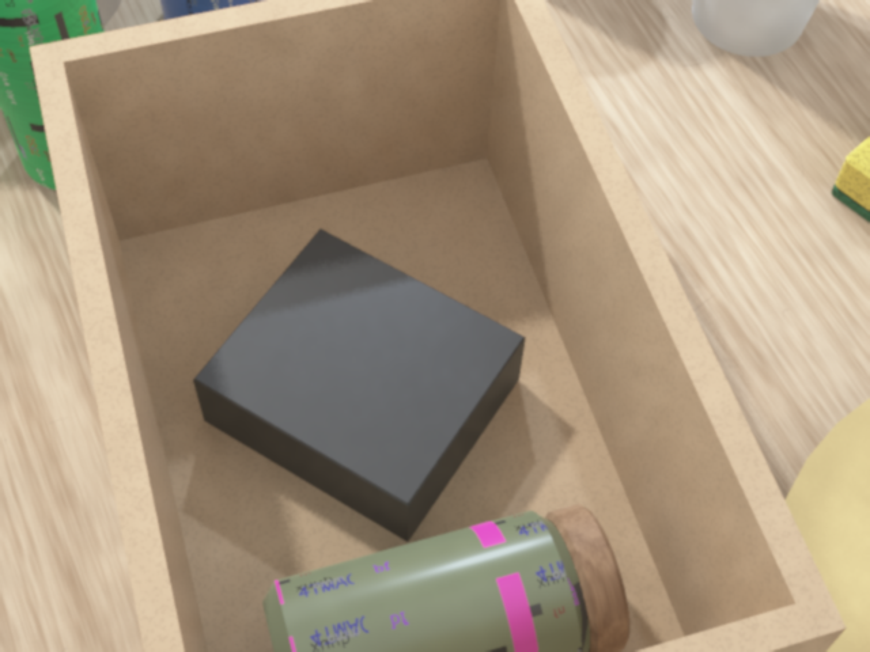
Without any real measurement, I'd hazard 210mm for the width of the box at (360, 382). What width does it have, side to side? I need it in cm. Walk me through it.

Depth ≈ 53.3 cm
Edges: (250, 311), (473, 444)
Size in pixels = sqrt((473 - 250)^2 + (444 - 311)^2) = 260 px
Focal length ≈ 1300 px
Physical size = depth * size in pixels / focal length = 53.3 * 260 / 1300 = 10.7 cm
